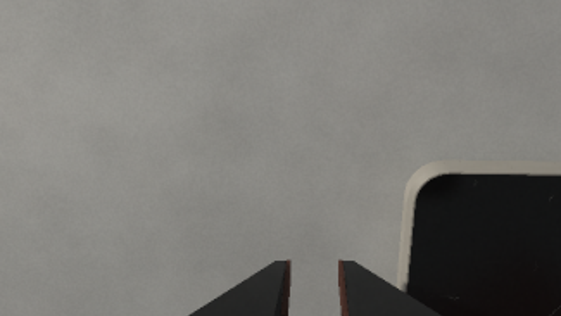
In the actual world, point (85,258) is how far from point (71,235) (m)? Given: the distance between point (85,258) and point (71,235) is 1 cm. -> 0.01 m
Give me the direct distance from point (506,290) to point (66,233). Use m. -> 0.161 m
